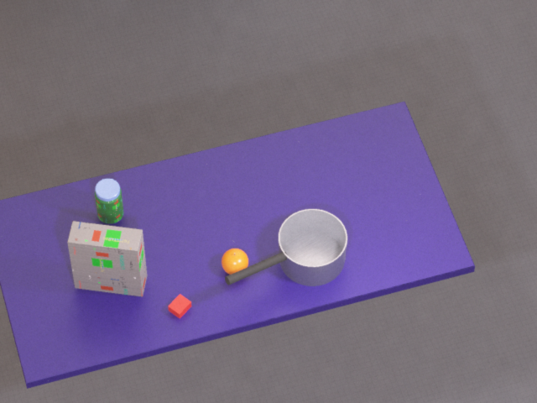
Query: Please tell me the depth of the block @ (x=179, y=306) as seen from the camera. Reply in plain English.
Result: Along the camera's viewing axis, the block @ (x=179, y=306) is 4.65 meters out.
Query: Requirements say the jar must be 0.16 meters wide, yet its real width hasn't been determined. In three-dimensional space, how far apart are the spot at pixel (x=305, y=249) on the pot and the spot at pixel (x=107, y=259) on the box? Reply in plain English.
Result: The spot at pixel (x=305, y=249) on the pot and the spot at pixel (x=107, y=259) on the box are 0.52 meters apart.
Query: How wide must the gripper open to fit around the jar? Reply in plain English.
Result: Width-wise, the jar comes in at 0.06 meters.
